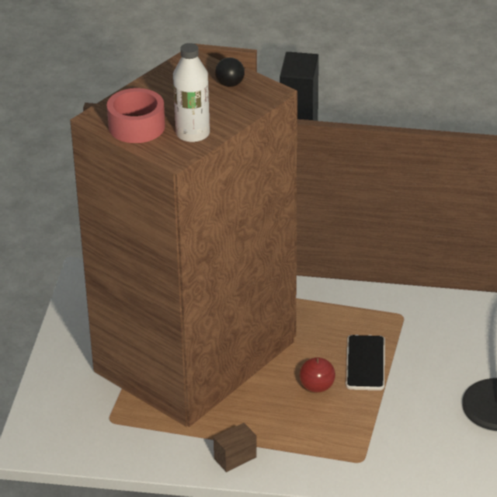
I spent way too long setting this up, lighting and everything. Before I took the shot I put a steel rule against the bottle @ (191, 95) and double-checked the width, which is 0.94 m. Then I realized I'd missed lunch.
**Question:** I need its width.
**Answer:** Roughly 0.06 m. The 0.94 m figure must have the wrong number or unit.

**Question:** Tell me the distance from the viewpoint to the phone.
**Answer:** 3.56 m.

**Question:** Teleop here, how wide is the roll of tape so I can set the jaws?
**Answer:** 0.1 m.

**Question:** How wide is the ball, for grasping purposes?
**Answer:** 0.05 m.

